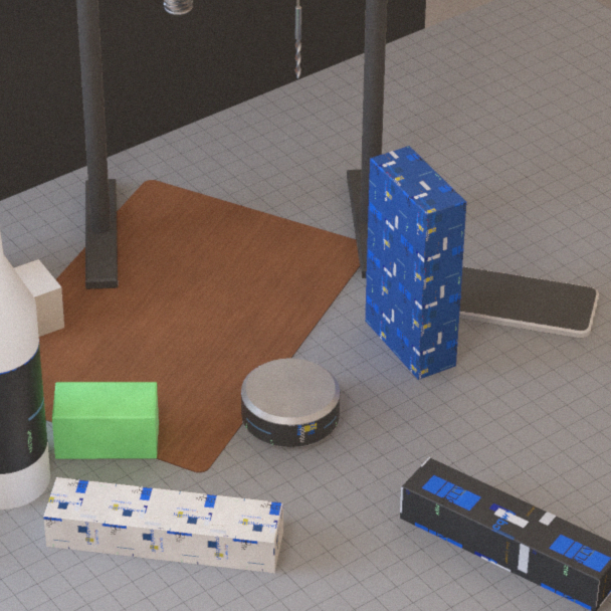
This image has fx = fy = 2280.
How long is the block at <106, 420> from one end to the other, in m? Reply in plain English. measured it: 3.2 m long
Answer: I think there's been a mix-up: it looks like 0.09 m, not 3.2 m.
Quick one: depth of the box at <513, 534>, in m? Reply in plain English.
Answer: About 1.82 m from the camera.
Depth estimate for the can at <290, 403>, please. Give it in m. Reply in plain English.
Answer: Roughly 1.95 m.
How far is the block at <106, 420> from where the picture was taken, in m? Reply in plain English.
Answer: Somewhere near 1.92 m.
